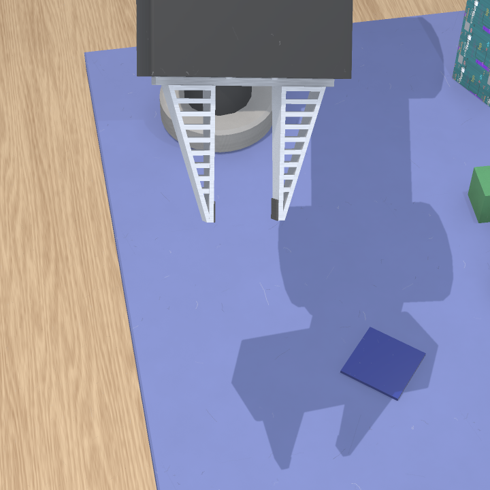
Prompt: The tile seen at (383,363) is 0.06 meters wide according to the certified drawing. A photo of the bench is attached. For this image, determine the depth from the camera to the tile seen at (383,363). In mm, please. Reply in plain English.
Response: The camera sees the tile seen at (383,363) at a depth of 1122 millimeters.

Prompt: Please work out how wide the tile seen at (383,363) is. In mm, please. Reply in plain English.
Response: The true width of the tile seen at (383,363) is 60 millimeters.

